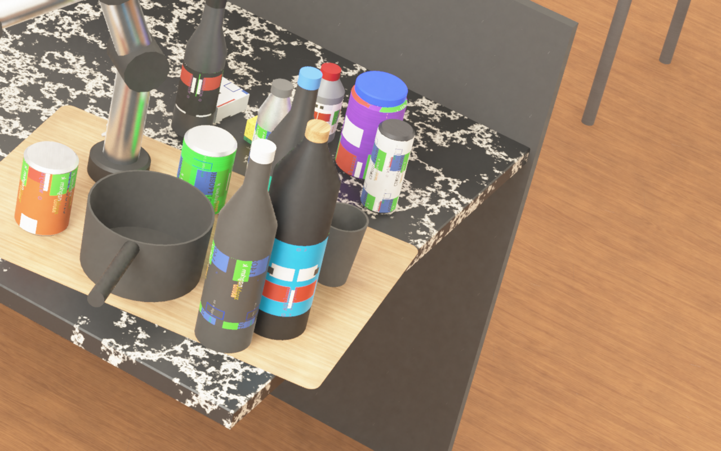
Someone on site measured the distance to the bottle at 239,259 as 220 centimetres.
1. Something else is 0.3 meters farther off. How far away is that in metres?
That comes to 2.5 meters.
